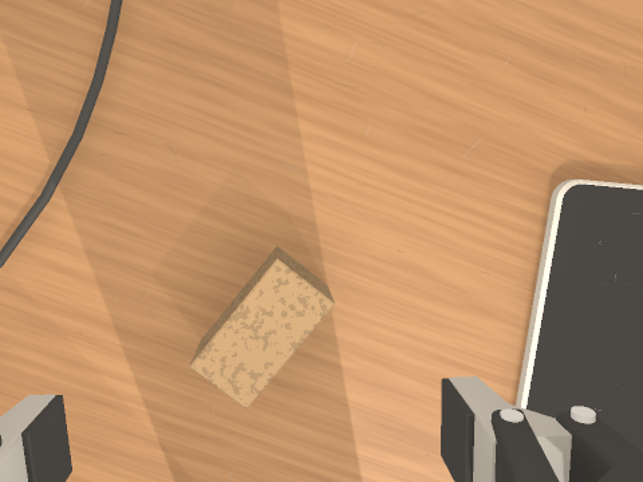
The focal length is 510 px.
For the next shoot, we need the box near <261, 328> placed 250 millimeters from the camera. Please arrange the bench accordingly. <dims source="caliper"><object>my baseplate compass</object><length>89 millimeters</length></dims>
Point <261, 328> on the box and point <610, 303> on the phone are 171 millimeters apart.
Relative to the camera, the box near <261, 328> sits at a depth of 219 millimeters.
